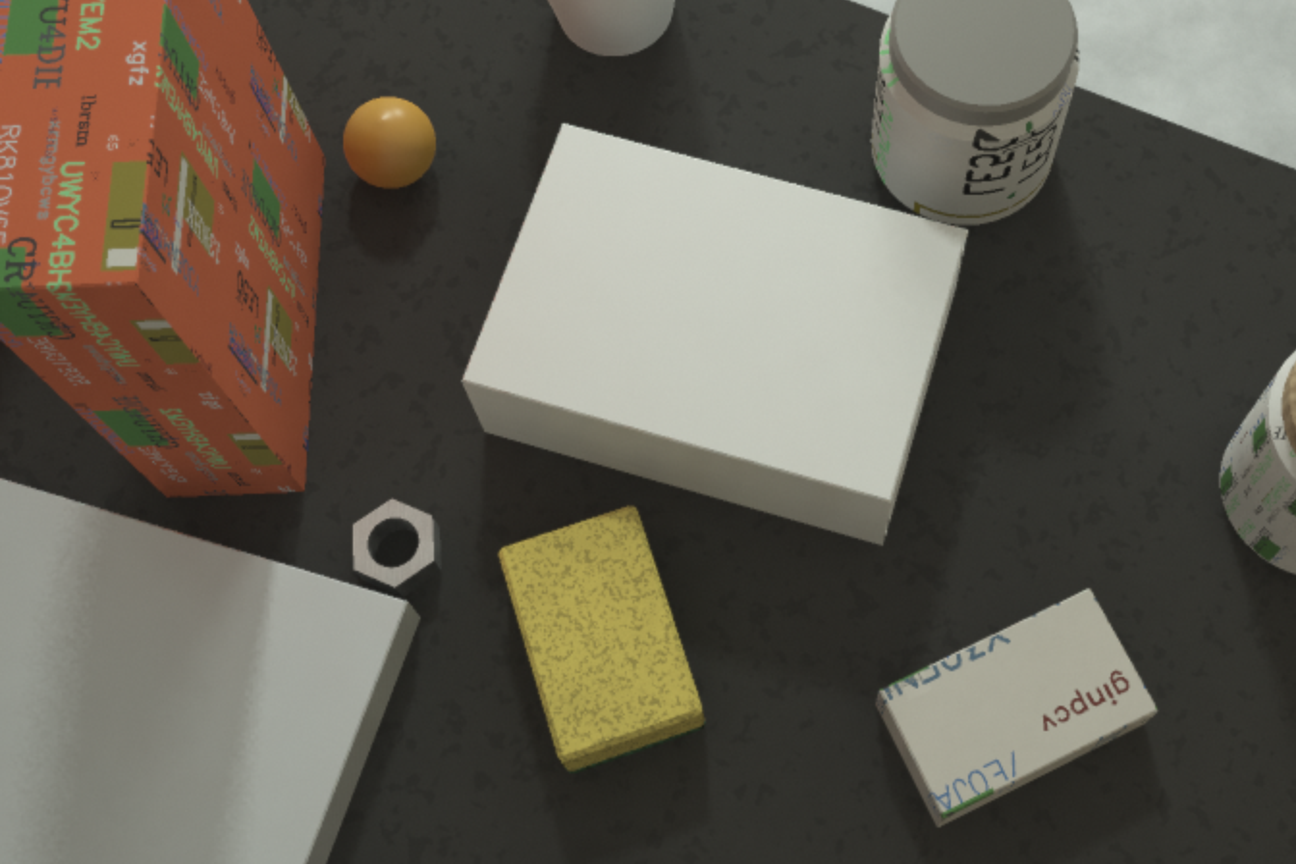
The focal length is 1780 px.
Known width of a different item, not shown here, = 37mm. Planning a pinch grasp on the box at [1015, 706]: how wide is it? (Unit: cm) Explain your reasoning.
Depth: about 67.7 cm
Endpoints: (984, 641), (1049, 771)
Size in pixels = sqrt((1049 - 984)^2 + (771 - 641)^2) = 145 px
Physical size = depth * size in pixels / focal length = 67.7 * 145 / 1780 = 5.5 cm
